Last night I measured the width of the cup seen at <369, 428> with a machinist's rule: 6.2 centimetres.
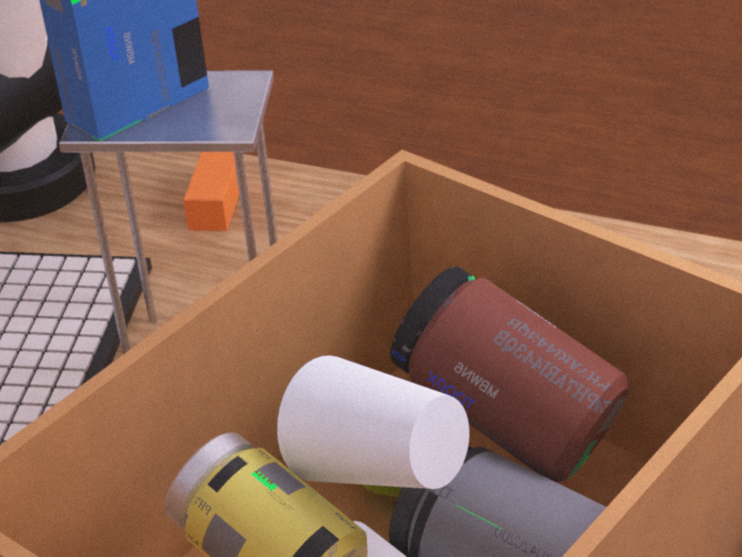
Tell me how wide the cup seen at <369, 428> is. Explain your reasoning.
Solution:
Actual span: about 6.2 cm (as stated)
There's nothing to calculate: the width is 6.2 cm.
